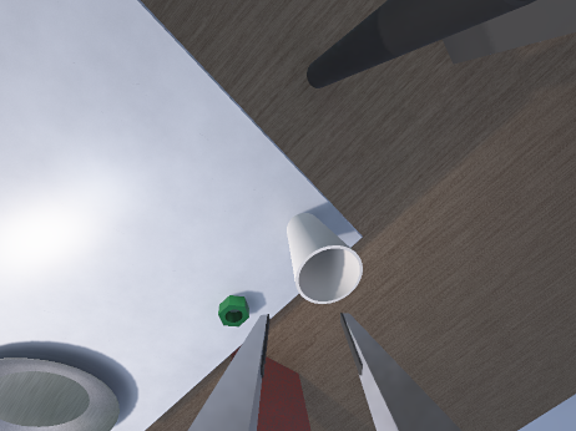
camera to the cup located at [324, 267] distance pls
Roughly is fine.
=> 0.28 m.
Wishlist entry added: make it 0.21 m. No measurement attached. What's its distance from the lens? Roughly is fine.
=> 0.28 m.
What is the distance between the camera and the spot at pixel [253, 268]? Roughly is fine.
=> 0.33 m.
